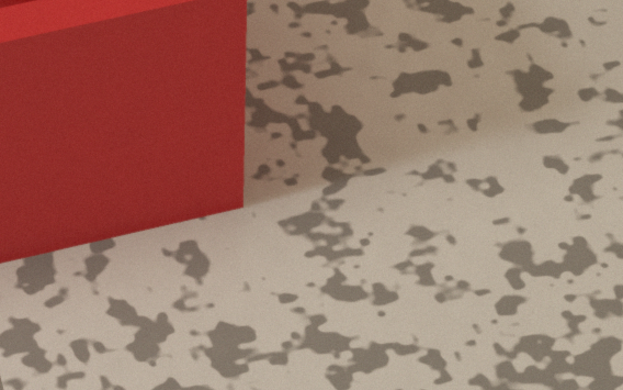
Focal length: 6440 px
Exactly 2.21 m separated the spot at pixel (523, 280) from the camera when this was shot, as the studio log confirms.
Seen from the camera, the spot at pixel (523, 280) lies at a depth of 2.21 m.
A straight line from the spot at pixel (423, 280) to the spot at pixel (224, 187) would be 0.08 m long.
